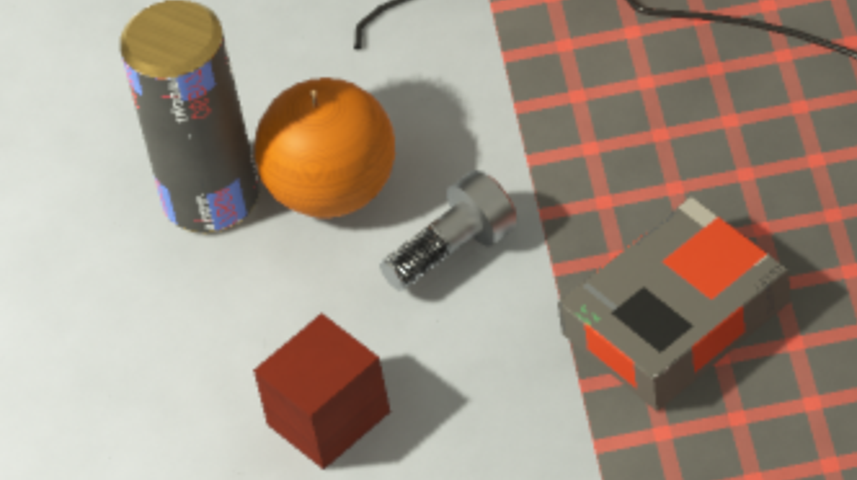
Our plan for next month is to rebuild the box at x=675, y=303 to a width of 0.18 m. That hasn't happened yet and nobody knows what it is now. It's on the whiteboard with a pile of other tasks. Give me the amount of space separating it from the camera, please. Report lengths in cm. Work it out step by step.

True span ≈ 9.8 cm
Edges: (600, 362), (748, 241)
Apparent span = √((748 - 600)² + (362 - 241)²) = 191 px
Focal length ≈ 3500 px
Depth = focal length × true span / apparent span = 3500 × 9.8 / 191 = 179.6 cm
